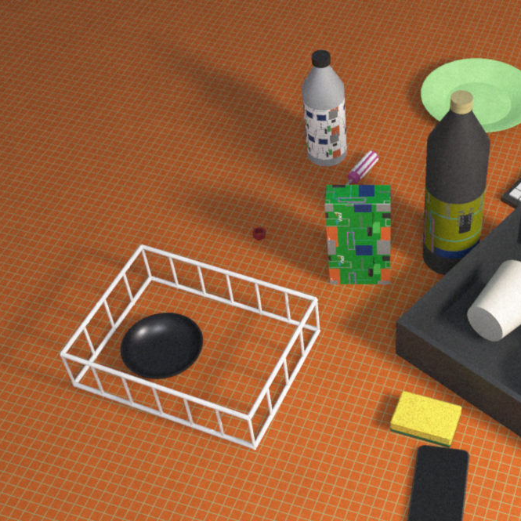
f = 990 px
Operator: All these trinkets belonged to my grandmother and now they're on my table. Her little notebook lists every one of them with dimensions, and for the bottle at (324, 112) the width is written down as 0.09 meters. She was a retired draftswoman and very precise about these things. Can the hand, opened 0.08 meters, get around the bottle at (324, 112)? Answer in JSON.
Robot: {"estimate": false}
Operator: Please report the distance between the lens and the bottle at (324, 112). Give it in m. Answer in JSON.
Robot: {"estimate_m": 2.17}
